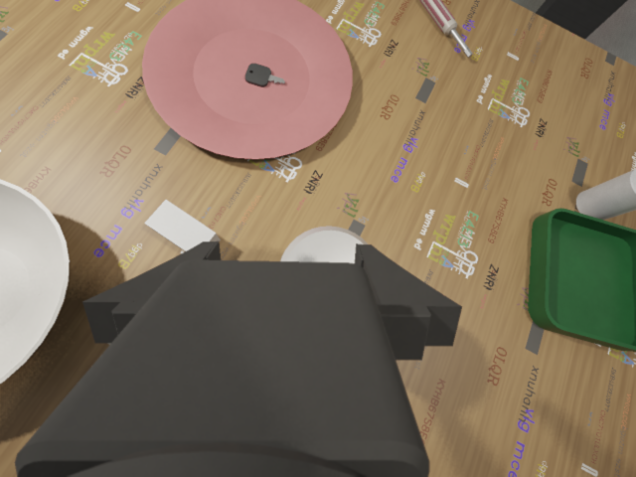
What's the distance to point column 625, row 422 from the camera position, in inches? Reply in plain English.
Depth: 12.5 inches.
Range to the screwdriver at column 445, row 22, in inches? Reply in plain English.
About 16.1 inches from the camera.
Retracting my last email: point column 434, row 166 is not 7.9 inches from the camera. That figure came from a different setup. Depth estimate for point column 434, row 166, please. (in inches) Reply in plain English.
It's 14.4 inches away.
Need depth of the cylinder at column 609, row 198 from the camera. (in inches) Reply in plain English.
About 13.4 inches.
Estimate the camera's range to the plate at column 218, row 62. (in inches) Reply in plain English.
Roughly 14.1 inches.
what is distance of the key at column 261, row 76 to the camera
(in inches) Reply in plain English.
Its depth is about 14.1 inches.
